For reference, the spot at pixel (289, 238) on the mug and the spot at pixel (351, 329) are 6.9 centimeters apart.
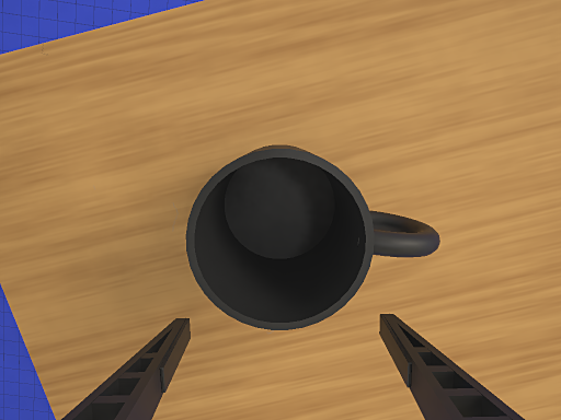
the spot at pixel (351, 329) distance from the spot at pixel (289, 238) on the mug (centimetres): 6.9
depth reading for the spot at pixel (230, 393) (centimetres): 23.5
